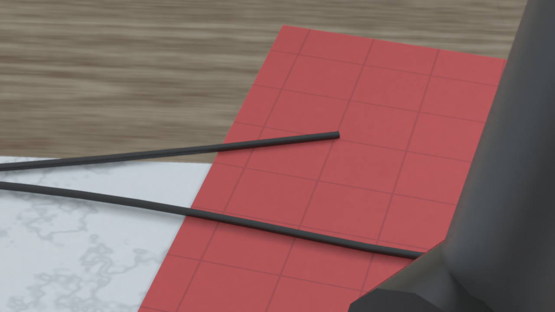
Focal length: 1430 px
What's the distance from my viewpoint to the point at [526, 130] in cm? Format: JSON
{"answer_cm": 27.6}

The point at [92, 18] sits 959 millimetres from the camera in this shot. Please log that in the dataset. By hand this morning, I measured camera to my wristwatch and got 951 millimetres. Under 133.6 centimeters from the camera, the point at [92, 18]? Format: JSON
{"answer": true}

